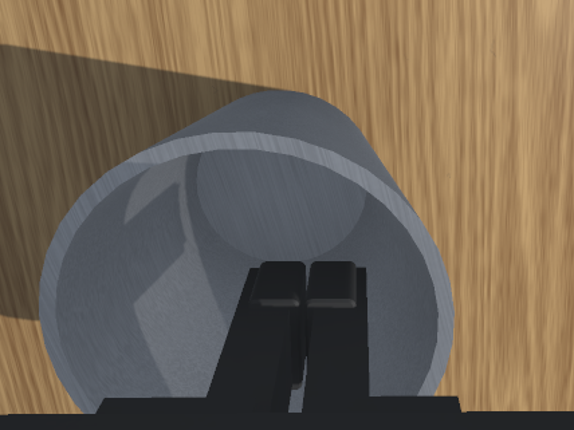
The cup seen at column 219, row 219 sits 20.8 cm from the camera.
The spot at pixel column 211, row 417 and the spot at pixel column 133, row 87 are 14.9 cm apart.
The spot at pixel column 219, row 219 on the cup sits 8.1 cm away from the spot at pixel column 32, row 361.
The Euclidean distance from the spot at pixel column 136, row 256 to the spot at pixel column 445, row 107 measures 9.1 cm.
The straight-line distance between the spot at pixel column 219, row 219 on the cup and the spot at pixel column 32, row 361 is 8.1 cm.
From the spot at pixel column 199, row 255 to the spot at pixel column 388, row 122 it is 6.3 cm.
